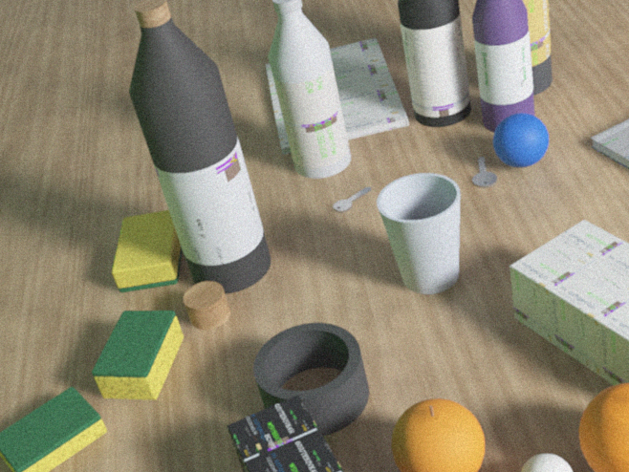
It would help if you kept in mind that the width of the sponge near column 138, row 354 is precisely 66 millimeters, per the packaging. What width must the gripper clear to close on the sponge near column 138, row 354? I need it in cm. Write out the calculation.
Actual size ≈ 6.6 cm (your figure)
No estimate is needed, so the answer is 6.6 cm.
